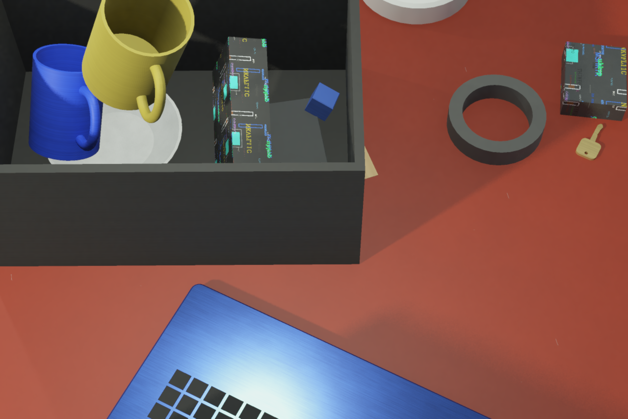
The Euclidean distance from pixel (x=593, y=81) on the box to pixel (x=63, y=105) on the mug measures 57 cm.
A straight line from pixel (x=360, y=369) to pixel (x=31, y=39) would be 51.4 cm long.
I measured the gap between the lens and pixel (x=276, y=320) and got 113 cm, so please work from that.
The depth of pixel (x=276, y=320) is 113 cm.
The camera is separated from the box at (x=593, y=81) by 126.7 cm.
